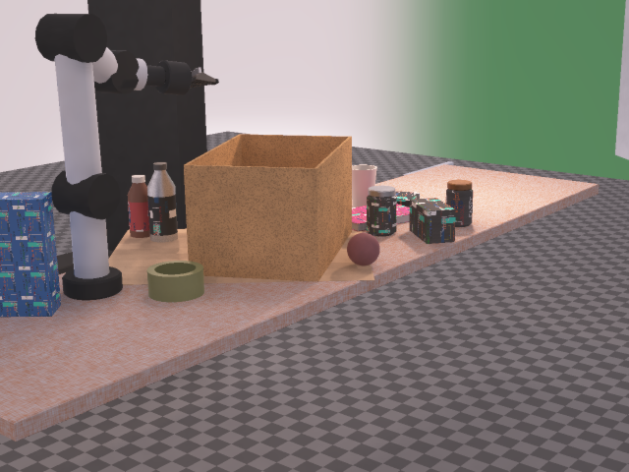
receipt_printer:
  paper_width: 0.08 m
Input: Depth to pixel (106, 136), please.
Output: about 3.39 m
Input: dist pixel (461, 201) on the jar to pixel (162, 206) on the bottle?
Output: about 0.68 m
